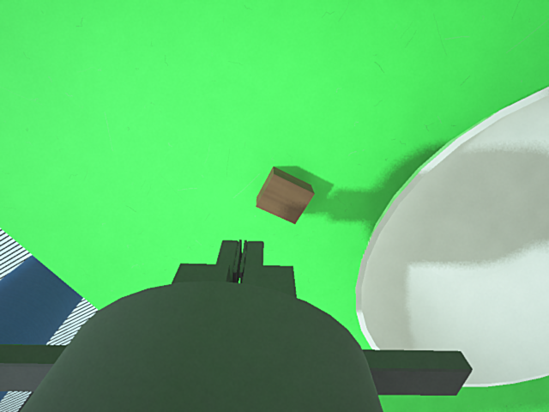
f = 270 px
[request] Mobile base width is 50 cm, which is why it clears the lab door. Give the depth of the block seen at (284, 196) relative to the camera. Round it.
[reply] Around 15 cm
